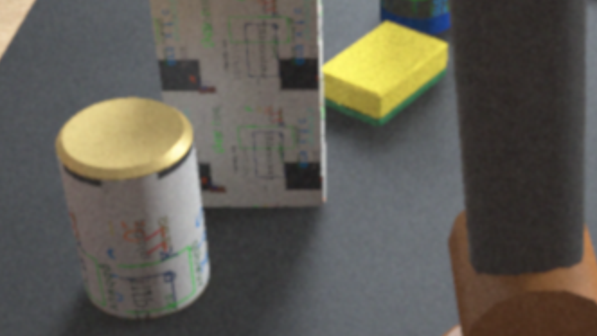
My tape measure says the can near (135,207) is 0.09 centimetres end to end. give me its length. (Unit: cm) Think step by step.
0.09 centimetres can't be right, so I'll go by the picture.
Distance ≈ 66.0 cm
Edges: (115, 99), (159, 314)
Size in pixels = sqrt((159 - 115)^2 + (314 - 99)^2) = 219 px
Focal length ≈ 1160 px
Physical size = distance * size in pixels / focal length = 66.0 * 219 / 1160 = 12.5 cm
